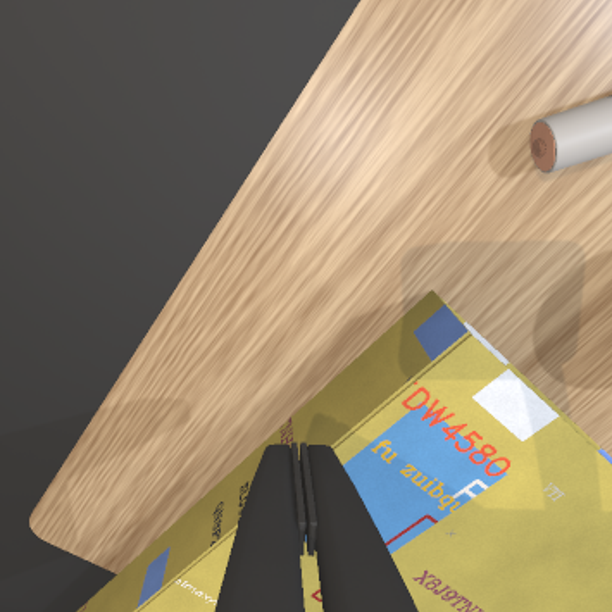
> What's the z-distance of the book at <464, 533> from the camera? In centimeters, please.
16 centimetres
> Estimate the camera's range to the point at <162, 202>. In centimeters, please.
14.5 centimetres
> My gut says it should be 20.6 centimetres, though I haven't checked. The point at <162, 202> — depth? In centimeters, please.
14.5 centimetres
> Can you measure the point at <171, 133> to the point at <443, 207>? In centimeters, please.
8.3 centimetres
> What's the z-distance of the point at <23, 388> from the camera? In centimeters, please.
16.5 centimetres
